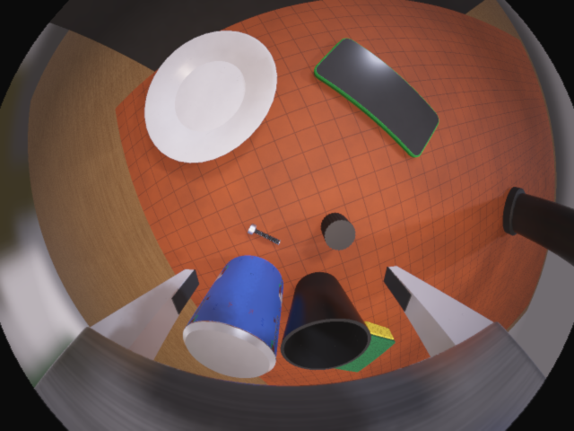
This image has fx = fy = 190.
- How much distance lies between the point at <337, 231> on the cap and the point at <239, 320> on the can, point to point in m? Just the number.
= 0.11
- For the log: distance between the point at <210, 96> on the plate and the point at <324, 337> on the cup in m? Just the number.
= 0.283
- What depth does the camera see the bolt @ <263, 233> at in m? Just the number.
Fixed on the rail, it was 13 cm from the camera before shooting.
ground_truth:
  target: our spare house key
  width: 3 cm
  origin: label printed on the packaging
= 0.13
